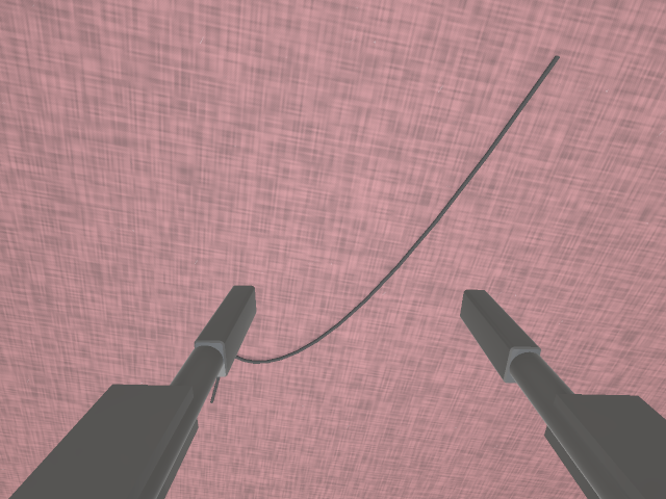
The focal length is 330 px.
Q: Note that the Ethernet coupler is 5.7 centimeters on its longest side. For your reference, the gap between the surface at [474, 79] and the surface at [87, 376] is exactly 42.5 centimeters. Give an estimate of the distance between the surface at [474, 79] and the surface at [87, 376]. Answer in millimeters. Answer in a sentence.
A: You said it's 425 mm.
